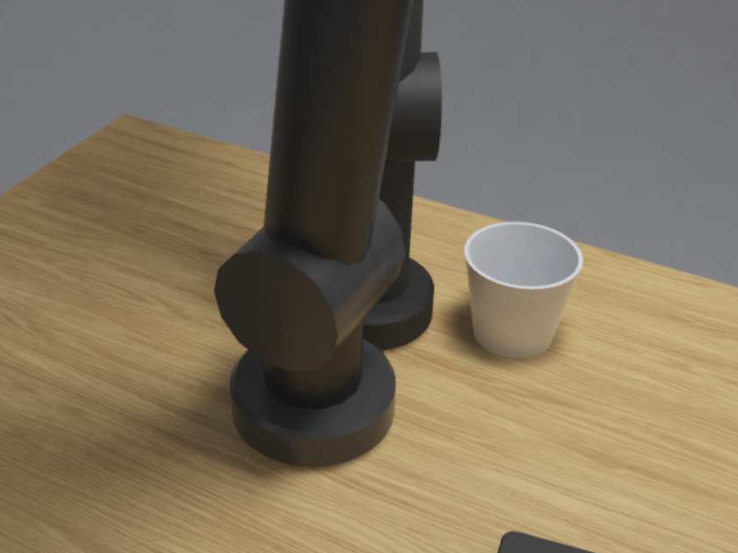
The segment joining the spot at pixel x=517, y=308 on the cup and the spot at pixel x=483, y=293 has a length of 28 mm.
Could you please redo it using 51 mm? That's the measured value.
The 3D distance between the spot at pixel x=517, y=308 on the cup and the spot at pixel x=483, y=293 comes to 51 mm.
